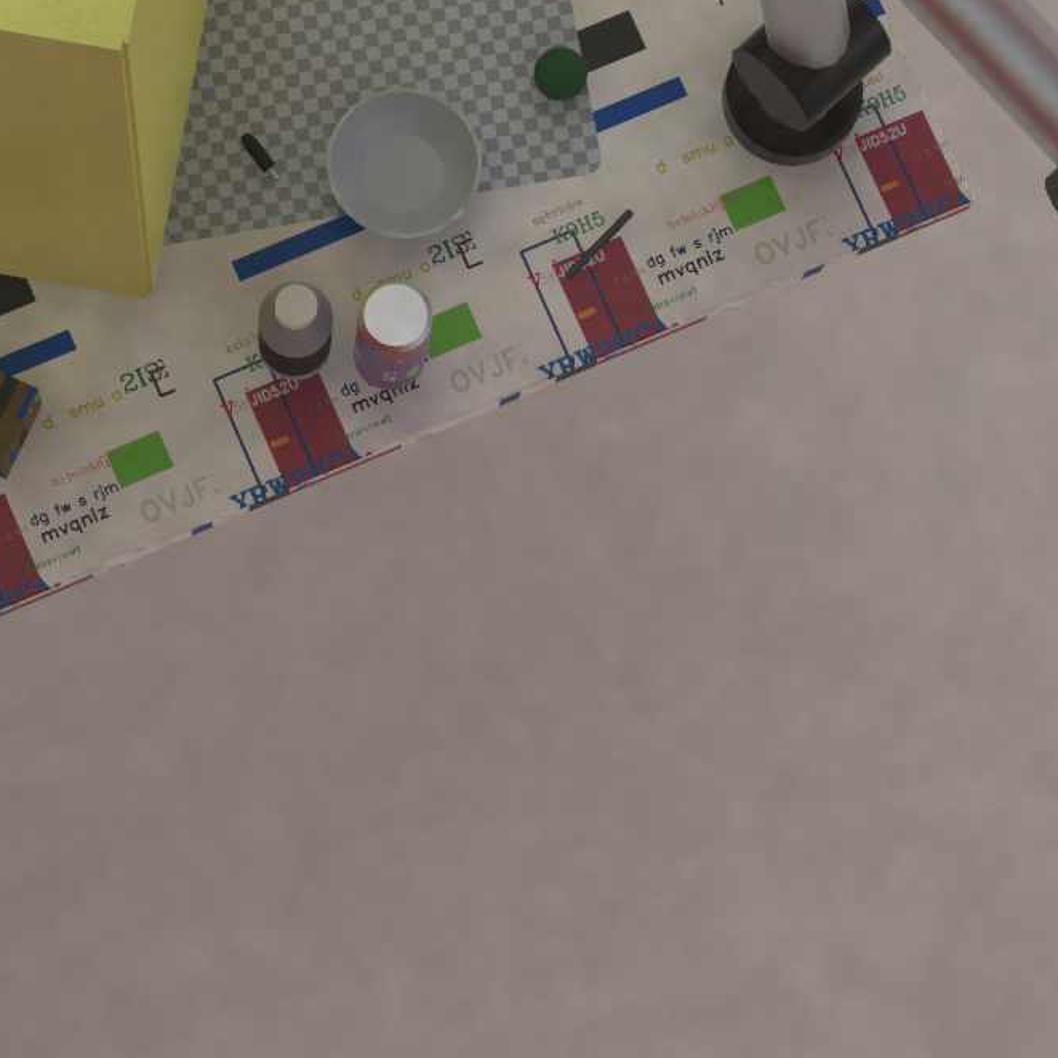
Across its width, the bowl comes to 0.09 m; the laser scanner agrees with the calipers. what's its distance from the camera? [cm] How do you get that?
Physical size = 9.0 cm (as stated)
Edges: (327, 163), (480, 163)
Size in pixels = 480 - 327 = 153 px
Focal length ≈ 4210 px
Distance = focal length · physical size / size in pixels = 4210 · 9.0 / 153 = 247.6 cm
